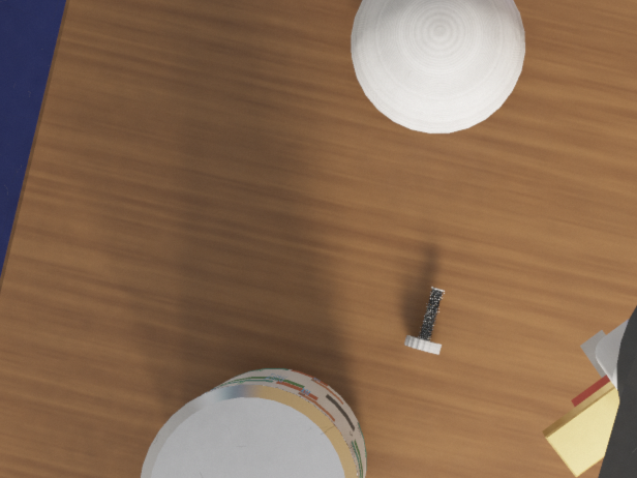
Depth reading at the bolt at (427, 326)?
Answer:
Roughly 0.623 metres.
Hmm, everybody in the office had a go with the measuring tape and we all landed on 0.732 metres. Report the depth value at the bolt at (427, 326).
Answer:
0.732 metres.
